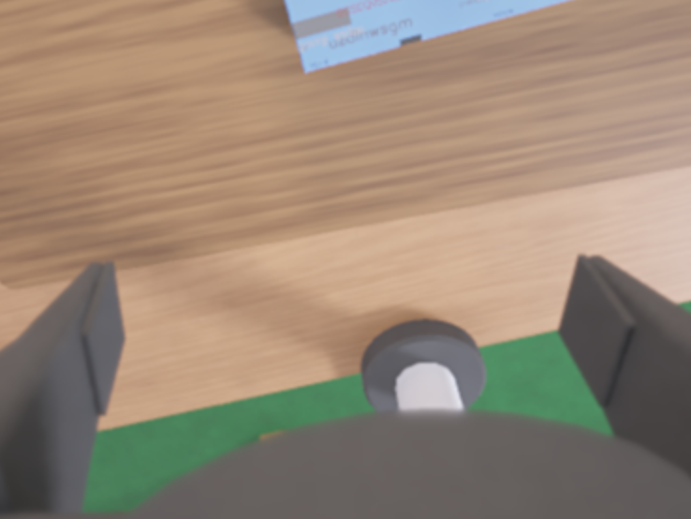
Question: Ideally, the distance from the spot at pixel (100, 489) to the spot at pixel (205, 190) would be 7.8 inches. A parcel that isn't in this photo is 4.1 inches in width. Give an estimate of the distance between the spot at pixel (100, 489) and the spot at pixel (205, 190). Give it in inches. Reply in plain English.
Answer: They're about 70.7 inches apart.

